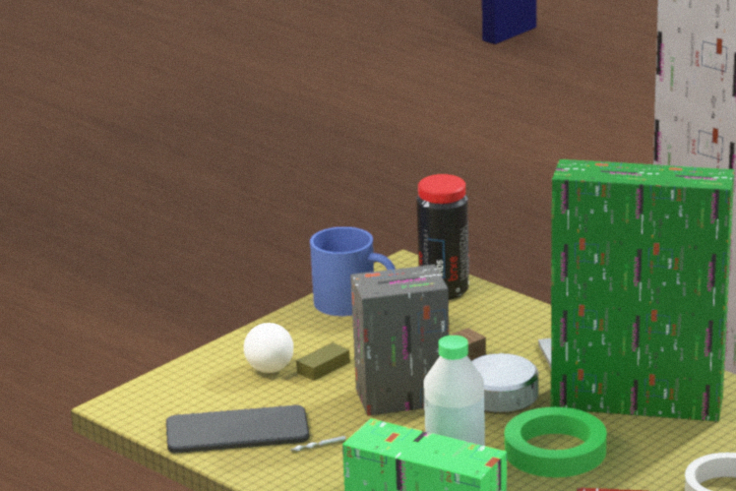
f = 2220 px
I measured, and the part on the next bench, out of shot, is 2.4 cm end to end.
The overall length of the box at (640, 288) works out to 28 cm.
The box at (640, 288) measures 19 cm across.
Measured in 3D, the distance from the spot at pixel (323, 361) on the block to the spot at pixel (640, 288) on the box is 39 cm.
